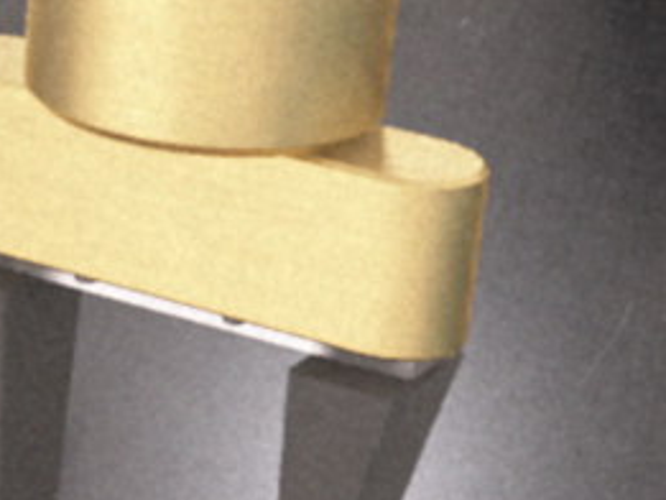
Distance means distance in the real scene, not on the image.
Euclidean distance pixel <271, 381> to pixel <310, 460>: 431 mm.
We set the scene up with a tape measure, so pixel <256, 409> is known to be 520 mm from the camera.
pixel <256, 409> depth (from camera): 520 mm.
